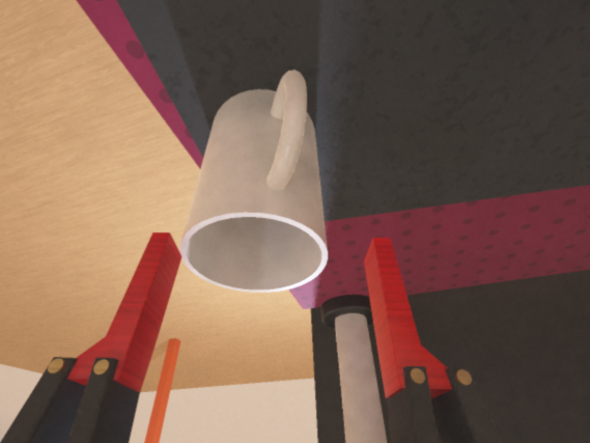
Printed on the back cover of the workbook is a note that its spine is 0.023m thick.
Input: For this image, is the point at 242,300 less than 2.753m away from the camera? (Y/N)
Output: Y.
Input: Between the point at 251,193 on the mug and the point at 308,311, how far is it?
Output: About 2.32m.
